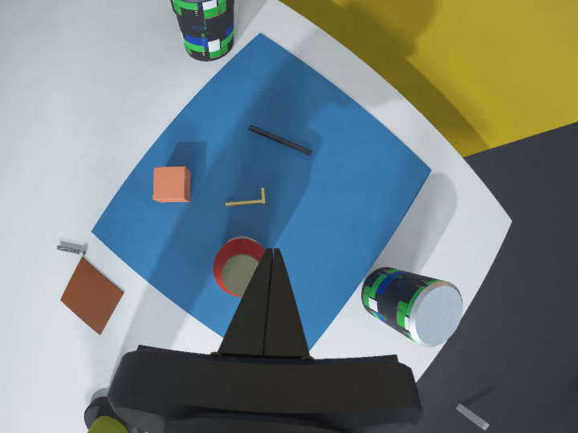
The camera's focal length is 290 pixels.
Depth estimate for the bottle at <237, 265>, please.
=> 204 mm
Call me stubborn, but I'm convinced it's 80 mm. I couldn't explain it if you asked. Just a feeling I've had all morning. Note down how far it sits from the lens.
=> 204 mm
